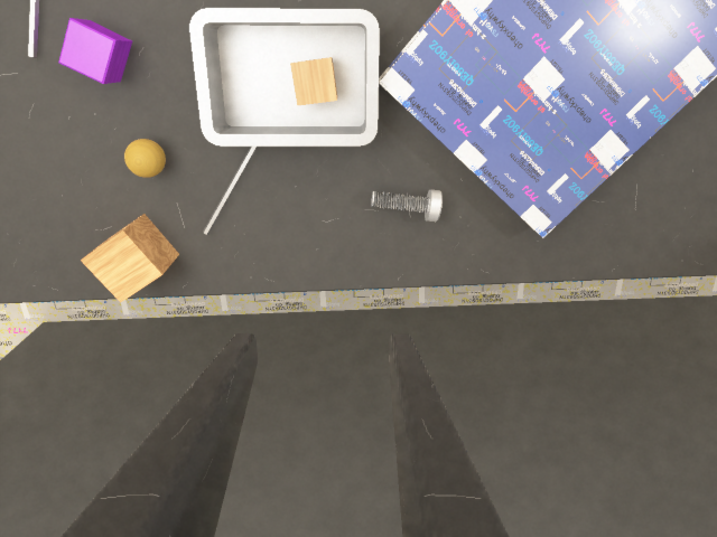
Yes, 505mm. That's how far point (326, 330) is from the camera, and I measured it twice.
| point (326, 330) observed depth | 505mm |
